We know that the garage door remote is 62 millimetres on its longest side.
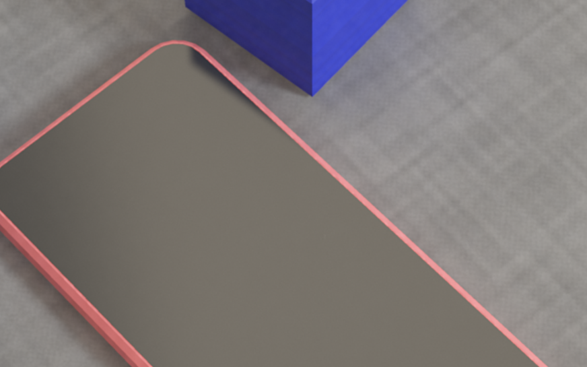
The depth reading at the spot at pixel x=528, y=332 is 454 millimetres.
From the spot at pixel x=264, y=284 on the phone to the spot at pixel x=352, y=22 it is 73 millimetres.
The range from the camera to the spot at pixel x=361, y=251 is 456 millimetres.
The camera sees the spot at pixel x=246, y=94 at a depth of 479 millimetres.
